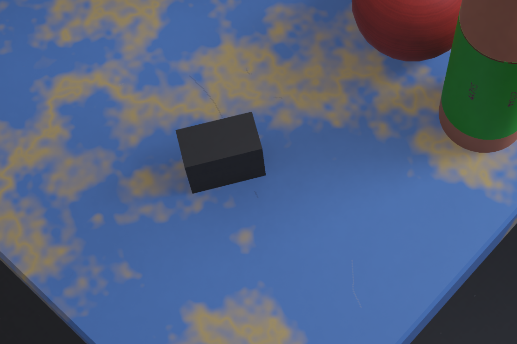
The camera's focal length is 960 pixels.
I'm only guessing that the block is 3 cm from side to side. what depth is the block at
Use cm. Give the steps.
Physical size ≈ 3.9 cm
Endpoints: (183, 162), (260, 142)
Size in the image = sqrt((260 - 183)^2 + (162 - 142)^2) = 80 px
Distance = focal length * physical size / size in the image = 960 * 3.9 / 80 = 46.8 cm
